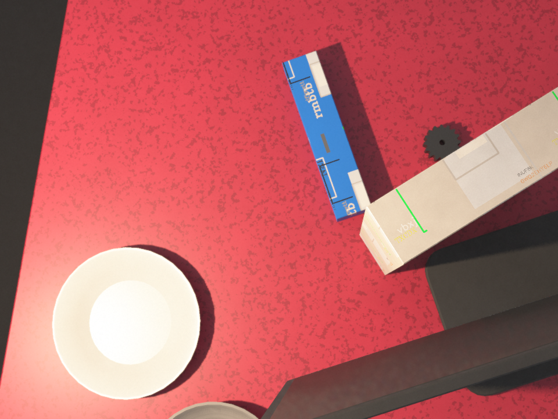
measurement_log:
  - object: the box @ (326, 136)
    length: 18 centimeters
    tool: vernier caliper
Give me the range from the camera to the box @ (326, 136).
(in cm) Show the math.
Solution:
Actual size ≈ 18.0 cm (your figure)
Opposite edges: (299, 56), (355, 215)
Size in pixels = √((355 - 299)² + (215 - 56)²) = 169 px
Focal length ≈ 790 px
Distance from the camera = focal length · actual size / size in pixels = 790 · 18.0 / 169 = 84.1 cm
